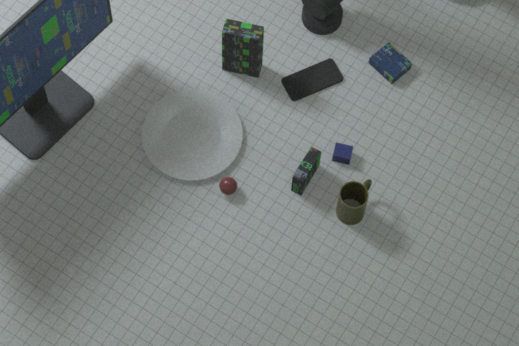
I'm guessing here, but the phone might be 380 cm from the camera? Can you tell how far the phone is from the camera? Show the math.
Real size ≈ 14.4 cm
Edges: (286, 90), (338, 68)
Size in the image = √((338 - 286)² + (90 - 68)²) = 56 px
Focal length ≈ 1250 px
Distance = focal length · real size / size in the image = 1250 · 14.4 / 56 = 321.4 cm
